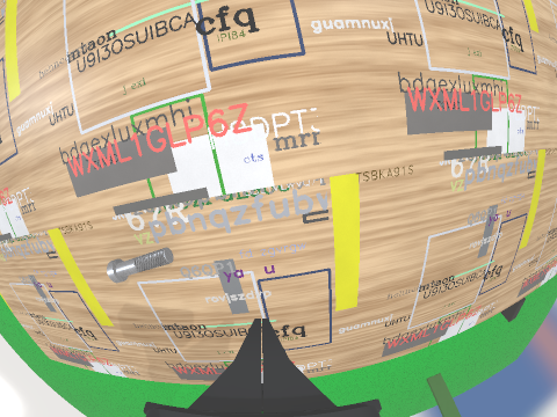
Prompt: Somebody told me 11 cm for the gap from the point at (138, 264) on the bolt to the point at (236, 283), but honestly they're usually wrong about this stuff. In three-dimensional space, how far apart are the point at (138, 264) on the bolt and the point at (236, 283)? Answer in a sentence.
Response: The distance is about 7.5 cm.

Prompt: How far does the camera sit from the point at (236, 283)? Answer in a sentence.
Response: It's roughly 18.4 cm from the lens.

